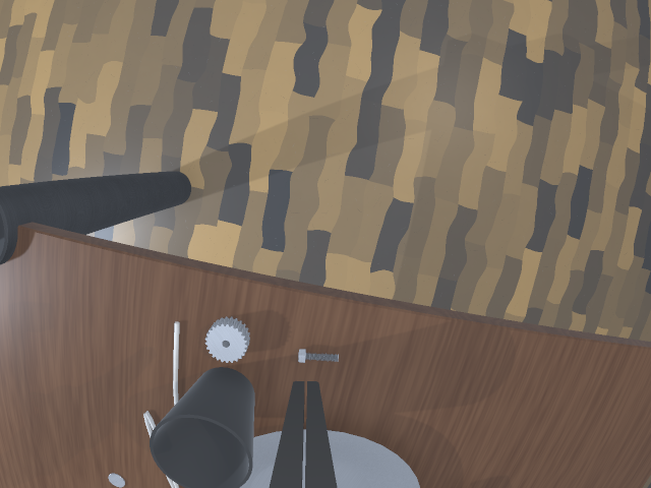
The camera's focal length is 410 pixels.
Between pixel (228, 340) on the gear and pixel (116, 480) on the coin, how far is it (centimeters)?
That's roughly 28.6 centimeters.

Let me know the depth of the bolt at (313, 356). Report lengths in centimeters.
Maybe 37.9 centimeters.

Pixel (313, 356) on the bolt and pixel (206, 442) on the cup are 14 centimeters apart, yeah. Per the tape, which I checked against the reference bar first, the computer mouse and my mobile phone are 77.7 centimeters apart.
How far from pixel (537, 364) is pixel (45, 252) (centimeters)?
Straight line: 55.7 centimeters.

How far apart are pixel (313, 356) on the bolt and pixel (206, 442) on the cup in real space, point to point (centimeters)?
It comes to 14 centimeters.

